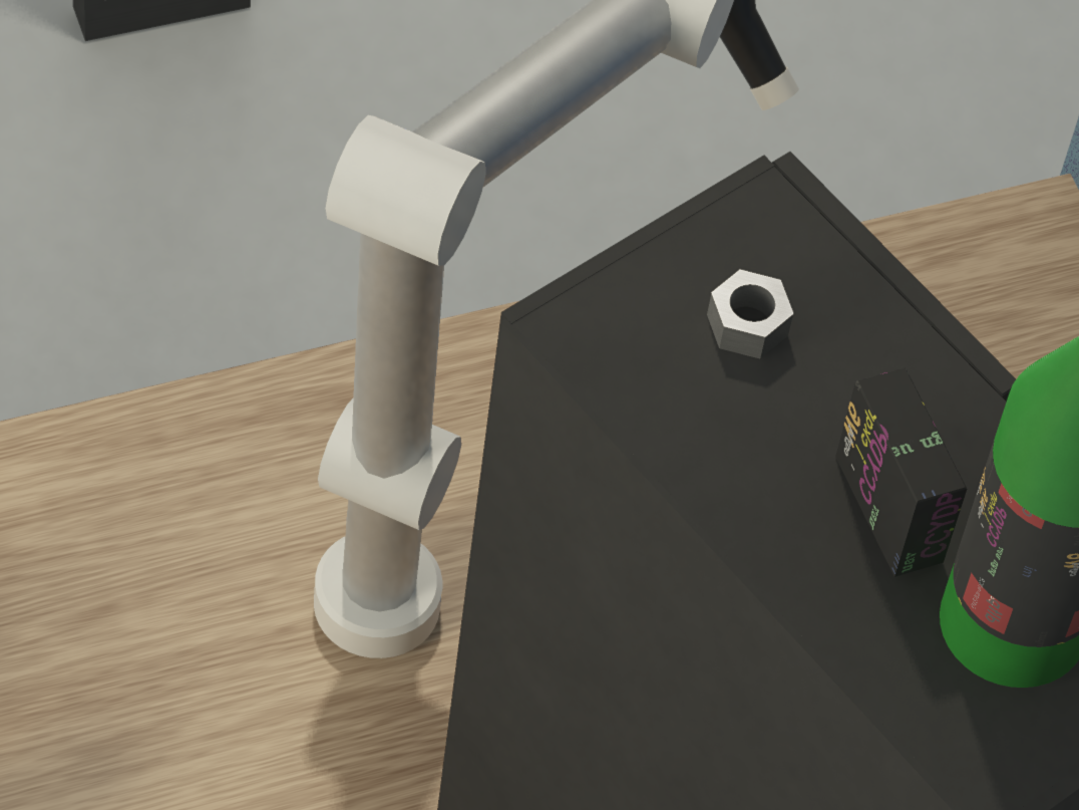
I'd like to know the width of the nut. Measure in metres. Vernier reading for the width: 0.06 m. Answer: 0.06 m
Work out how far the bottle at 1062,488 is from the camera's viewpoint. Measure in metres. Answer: ~2.45 m
